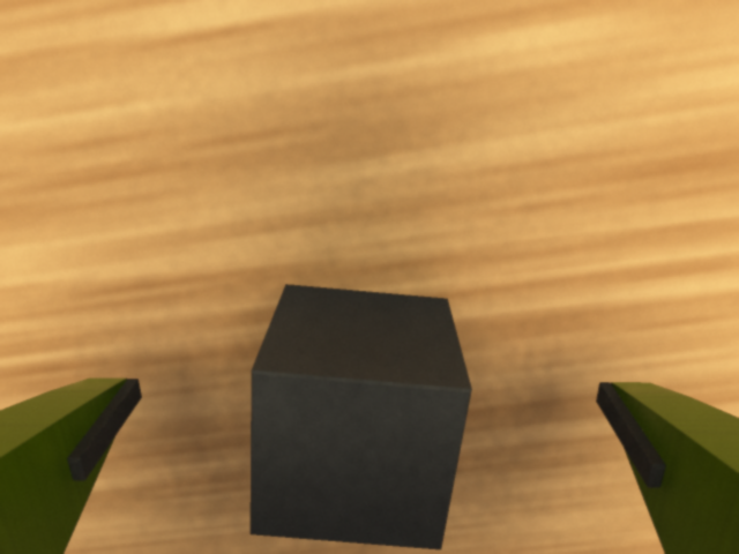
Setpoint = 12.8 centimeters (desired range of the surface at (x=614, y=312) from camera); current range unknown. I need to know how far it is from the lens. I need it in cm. 11.8 centimeters
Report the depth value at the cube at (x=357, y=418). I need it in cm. 8.8 centimeters
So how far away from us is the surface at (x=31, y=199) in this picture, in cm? 11 centimeters
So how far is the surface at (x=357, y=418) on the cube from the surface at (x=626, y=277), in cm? 6.6 centimeters
